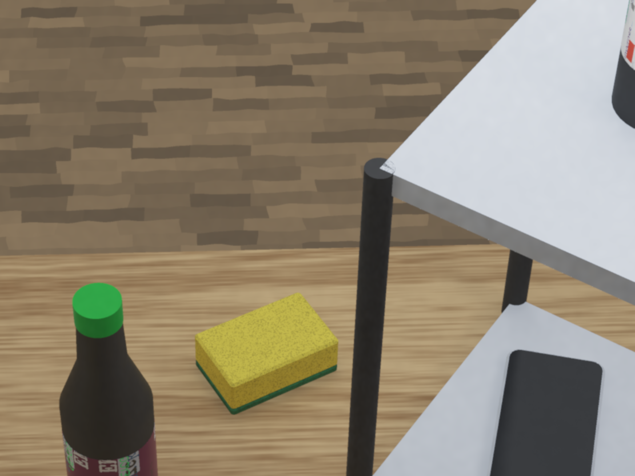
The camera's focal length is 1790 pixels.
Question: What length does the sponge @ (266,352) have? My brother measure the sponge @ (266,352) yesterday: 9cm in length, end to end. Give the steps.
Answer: Physical size ~ 9.0 cm (your figure)
Answer: 9.0 cm
